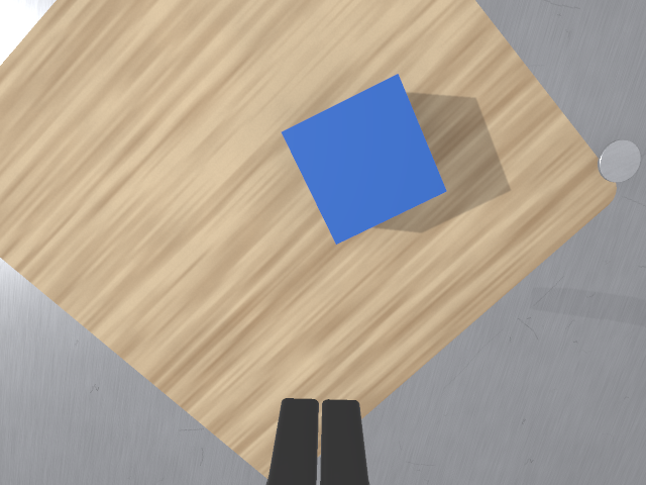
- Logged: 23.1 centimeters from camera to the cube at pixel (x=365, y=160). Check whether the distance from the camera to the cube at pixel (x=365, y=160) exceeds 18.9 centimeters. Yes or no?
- yes
